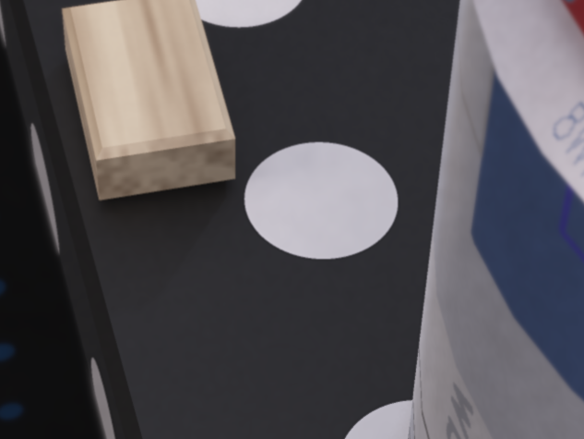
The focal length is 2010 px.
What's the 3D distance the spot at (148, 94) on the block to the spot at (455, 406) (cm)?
12.9 cm.
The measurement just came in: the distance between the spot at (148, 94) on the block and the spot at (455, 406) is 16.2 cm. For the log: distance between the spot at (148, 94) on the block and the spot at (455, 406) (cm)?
16.2 cm.
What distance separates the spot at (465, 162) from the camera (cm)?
18.9 cm.
